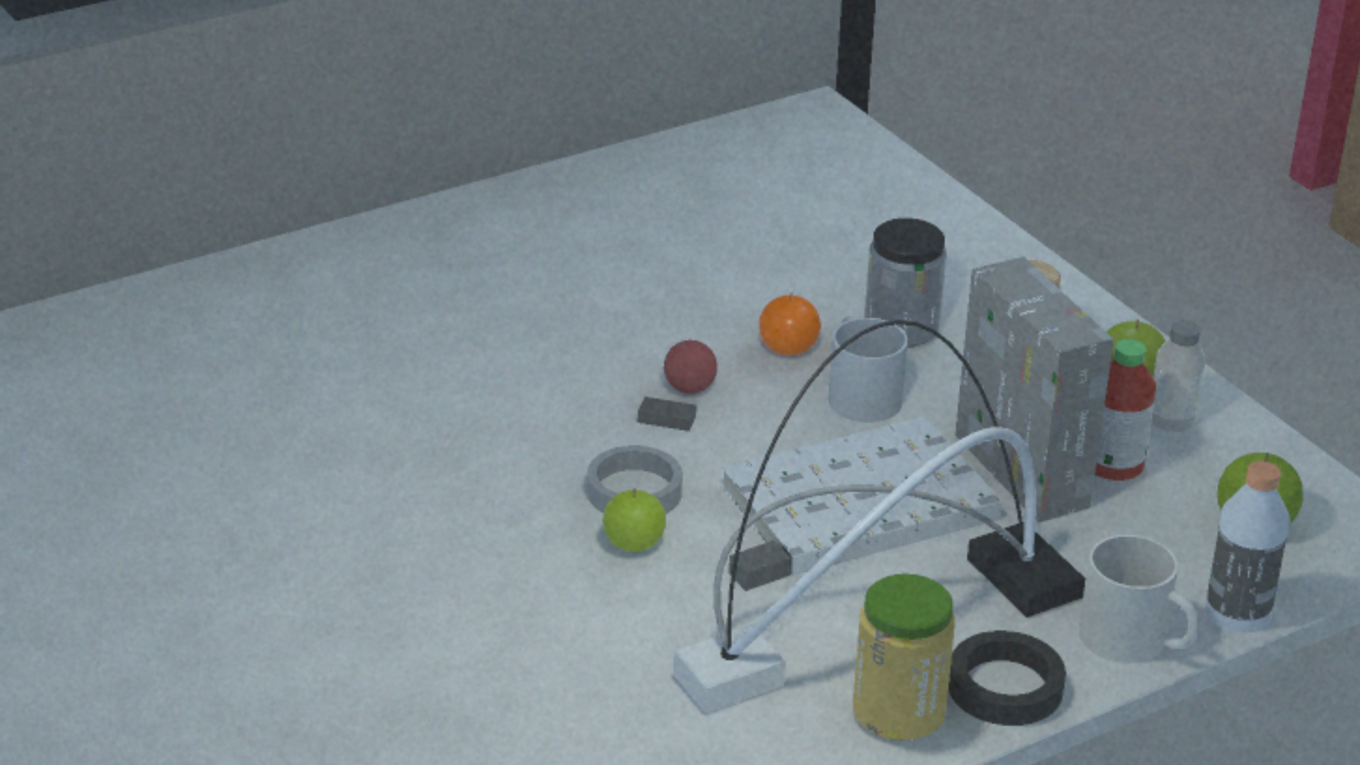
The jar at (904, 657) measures 8 centimetres across.
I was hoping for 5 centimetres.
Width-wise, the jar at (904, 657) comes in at 8 centimetres.
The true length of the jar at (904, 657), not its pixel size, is 15 centimetres.
